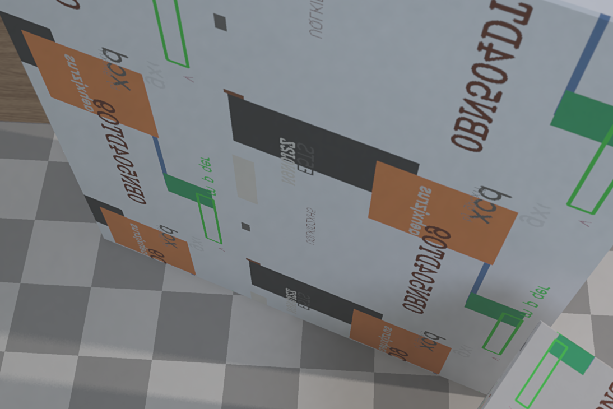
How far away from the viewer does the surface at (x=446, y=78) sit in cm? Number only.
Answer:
23.6
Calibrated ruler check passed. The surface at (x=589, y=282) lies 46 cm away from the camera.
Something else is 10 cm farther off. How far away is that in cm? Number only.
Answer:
56
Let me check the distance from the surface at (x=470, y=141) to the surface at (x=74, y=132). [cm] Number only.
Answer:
18.5
